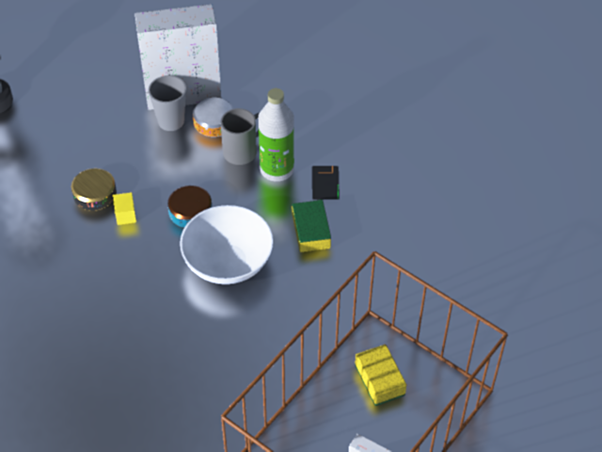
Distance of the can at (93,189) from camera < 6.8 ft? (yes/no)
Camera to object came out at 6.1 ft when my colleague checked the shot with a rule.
Yes.
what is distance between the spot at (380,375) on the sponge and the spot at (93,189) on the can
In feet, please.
1.8 ft.
